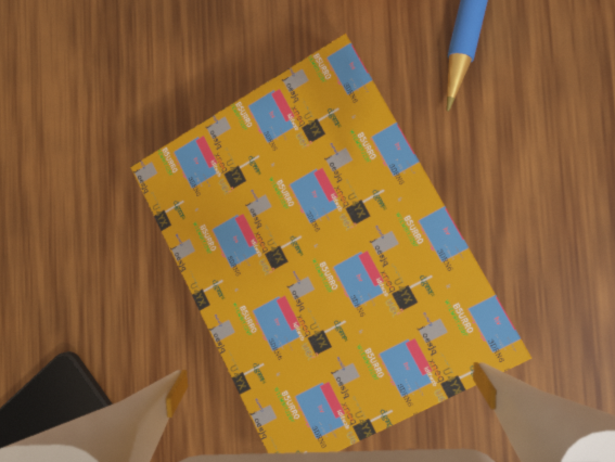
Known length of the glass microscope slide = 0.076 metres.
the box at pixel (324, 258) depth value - 0.289 metres
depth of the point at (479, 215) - 0.313 metres
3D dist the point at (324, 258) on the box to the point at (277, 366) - 0.068 metres
